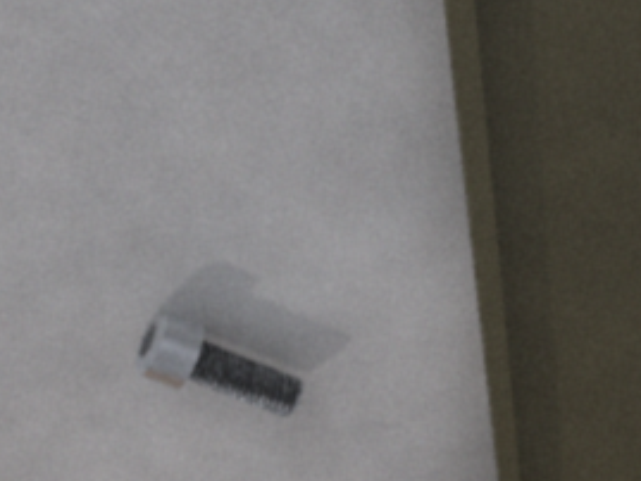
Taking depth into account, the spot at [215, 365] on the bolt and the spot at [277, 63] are 7.2 centimeters apart.
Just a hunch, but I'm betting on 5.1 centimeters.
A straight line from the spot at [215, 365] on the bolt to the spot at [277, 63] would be 7.2 centimeters long.
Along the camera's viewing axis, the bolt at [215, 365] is 27.2 centimeters out.
